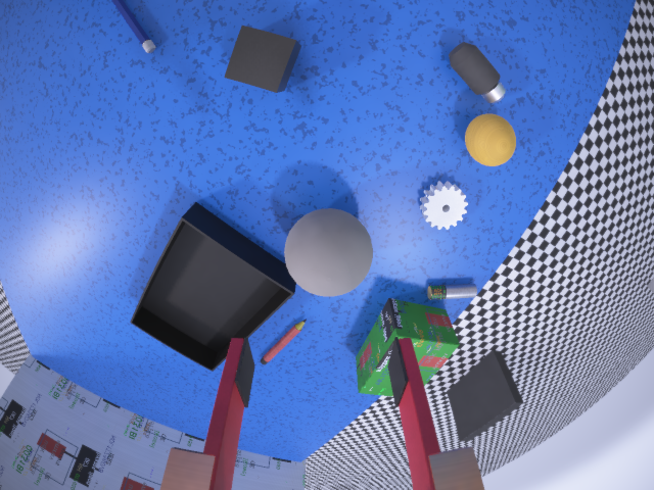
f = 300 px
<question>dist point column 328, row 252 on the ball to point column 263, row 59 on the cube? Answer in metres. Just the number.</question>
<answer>0.129</answer>
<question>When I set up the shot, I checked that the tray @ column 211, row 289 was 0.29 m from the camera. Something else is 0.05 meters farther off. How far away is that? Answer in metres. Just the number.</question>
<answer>0.34</answer>
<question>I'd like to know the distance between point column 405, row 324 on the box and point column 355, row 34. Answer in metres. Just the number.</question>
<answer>0.244</answer>
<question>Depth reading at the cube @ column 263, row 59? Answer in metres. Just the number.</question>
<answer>0.157</answer>
